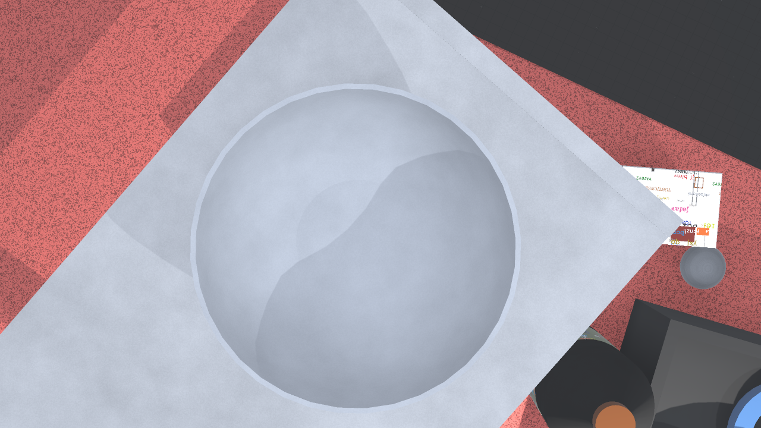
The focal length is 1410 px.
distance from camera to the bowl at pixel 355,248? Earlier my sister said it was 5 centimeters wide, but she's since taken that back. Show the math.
True span ≈ 18.3 cm
Edge pixels: (199, 300), (511, 196)
Span in the image = sqrt((511 - 199)^2 + (300 - 196)^2) = 329 px
Depth = focal length * true span / span in the image = 1410 * 18.3 / 329 = 78.4 cm
